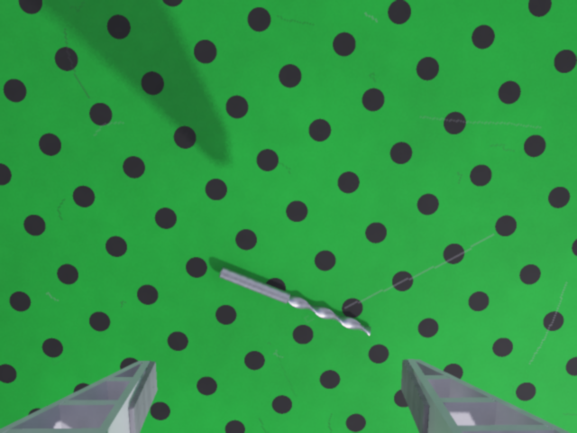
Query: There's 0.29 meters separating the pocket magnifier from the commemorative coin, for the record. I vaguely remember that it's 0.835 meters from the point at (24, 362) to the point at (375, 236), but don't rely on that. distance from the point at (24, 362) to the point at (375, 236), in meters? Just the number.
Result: 0.155
